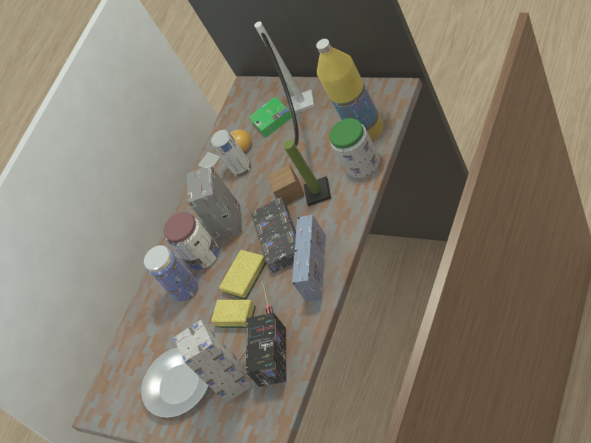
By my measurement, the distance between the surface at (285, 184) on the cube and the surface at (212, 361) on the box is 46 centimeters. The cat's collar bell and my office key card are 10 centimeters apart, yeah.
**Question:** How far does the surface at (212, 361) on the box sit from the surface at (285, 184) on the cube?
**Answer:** Based on your figure, 46 centimeters.

